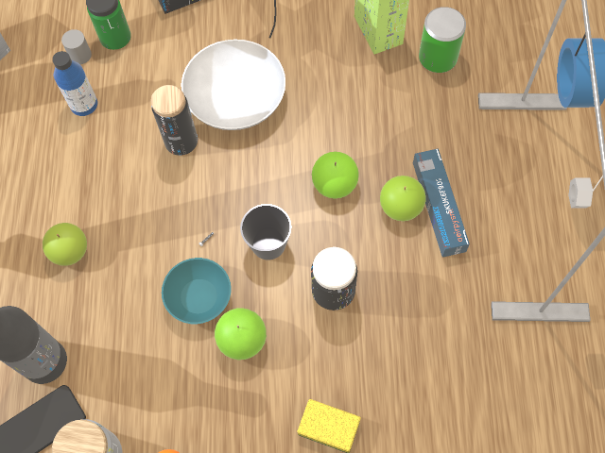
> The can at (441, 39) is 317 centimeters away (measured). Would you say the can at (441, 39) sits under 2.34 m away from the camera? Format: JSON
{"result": false}
